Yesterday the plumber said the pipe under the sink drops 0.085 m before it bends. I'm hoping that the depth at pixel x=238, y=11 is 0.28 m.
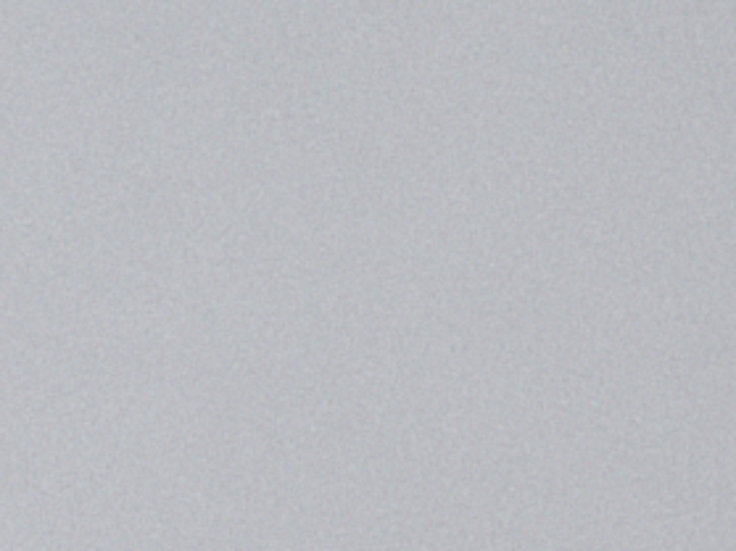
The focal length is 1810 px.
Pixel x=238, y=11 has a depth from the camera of 0.311 m.
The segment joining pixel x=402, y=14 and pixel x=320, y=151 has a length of 0.031 m.
